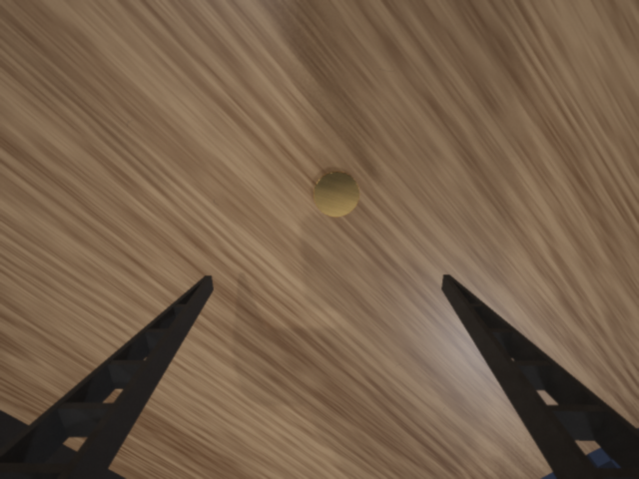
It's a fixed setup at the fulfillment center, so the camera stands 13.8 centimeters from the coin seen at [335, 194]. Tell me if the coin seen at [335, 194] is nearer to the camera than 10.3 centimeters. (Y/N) N
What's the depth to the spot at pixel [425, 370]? 17.7 centimeters
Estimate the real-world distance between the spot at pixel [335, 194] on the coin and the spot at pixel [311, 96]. 3.8 centimeters
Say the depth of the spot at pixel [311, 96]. 12.6 centimeters
